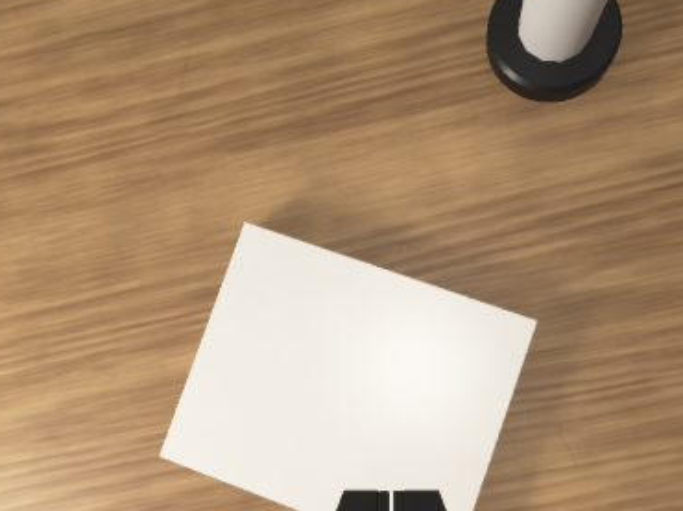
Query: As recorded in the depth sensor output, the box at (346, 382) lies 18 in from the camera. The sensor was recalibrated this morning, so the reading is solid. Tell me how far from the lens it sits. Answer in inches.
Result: 18 in
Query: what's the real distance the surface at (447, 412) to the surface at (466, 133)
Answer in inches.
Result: 8.5 in
